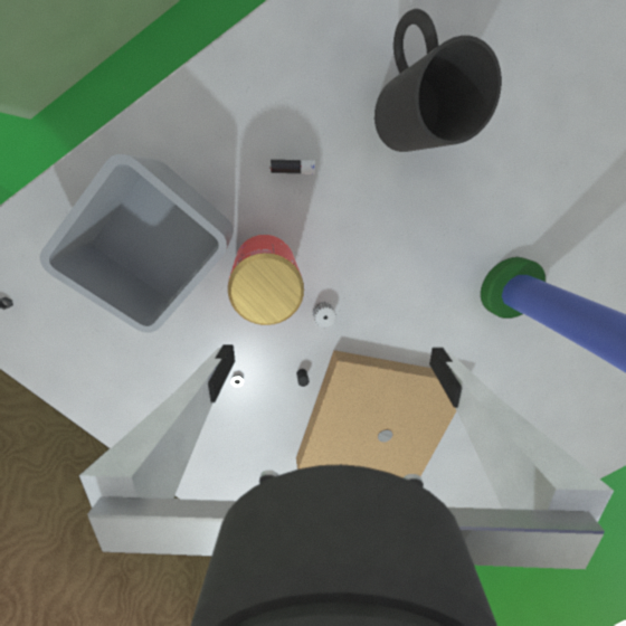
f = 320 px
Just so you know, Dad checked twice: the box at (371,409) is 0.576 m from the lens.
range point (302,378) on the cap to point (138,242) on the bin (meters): 0.32
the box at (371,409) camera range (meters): 0.576
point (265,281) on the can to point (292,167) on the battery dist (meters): 0.168
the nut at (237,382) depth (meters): 0.548
